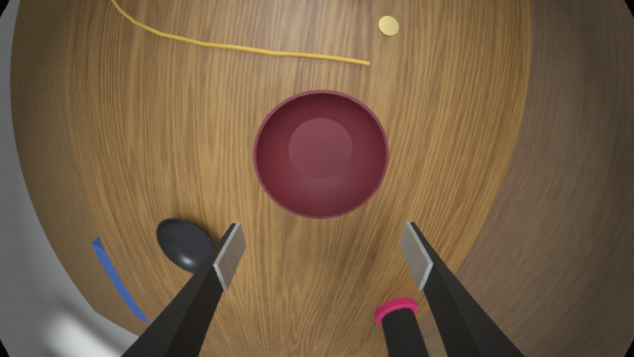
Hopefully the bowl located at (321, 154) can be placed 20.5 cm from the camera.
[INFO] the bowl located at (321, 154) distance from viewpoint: 24.4 cm
